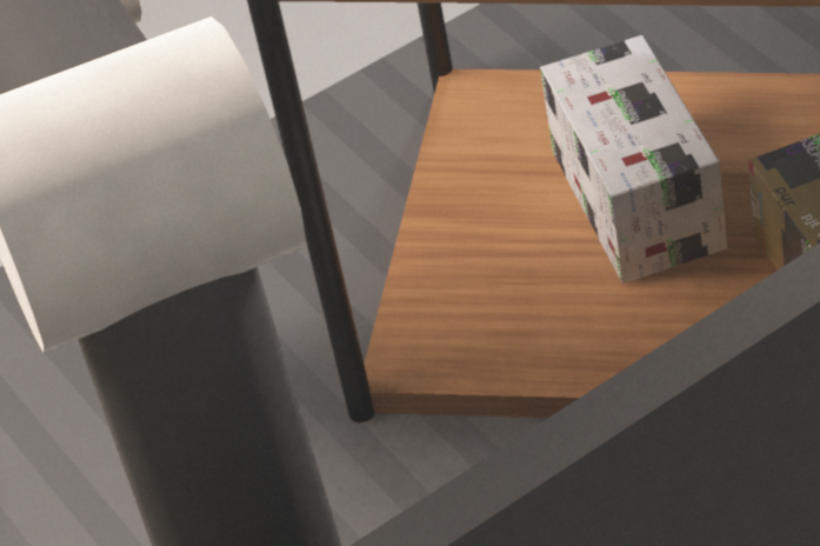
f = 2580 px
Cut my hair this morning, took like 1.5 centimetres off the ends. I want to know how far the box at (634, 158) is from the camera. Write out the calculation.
Real size ~ 14.0 cm
Opposite edges: (580, 54), (691, 260)
Size in the image = sqrt((691 - 580)**2 + (260 - 54)**2) = 234 px
Distance from the camera = focal length * real size / size in the image = 2580 * 14.0 / 234 = 154.4 cm
